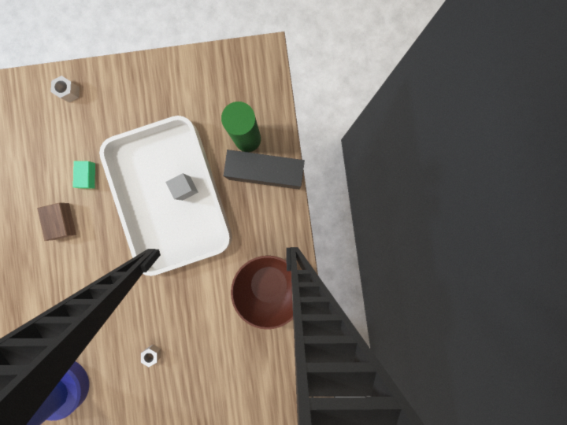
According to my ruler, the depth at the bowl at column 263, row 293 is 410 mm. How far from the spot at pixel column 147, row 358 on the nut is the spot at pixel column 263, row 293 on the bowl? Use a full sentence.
A string stretched from the spot at pixel column 263, row 293 on the bowl to the spot at pixel column 147, row 358 on the nut would measure 226 mm.
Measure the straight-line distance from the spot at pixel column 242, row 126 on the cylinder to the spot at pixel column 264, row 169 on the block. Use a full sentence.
The segment joining the spot at pixel column 242, row 126 on the cylinder and the spot at pixel column 264, row 169 on the block has a length of 74 mm.
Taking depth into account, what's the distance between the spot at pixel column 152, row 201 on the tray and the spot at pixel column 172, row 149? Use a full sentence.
The Euclidean distance from the spot at pixel column 152, row 201 on the tray to the spot at pixel column 172, row 149 measures 96 mm.
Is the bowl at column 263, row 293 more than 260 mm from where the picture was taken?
Yes
